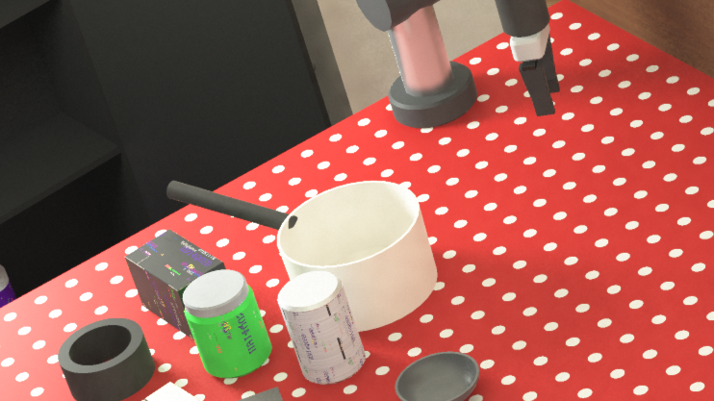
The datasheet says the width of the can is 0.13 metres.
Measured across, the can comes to 0.13 metres.
